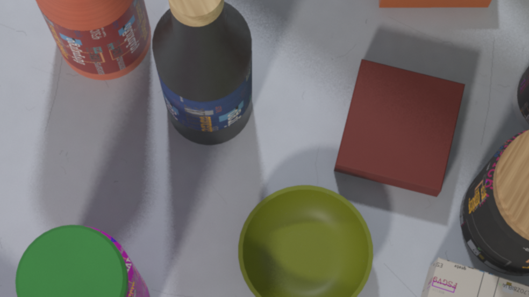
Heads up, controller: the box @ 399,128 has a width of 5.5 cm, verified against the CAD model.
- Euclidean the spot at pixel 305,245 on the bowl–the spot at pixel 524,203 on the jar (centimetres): 13.1
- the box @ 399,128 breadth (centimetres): 5.5
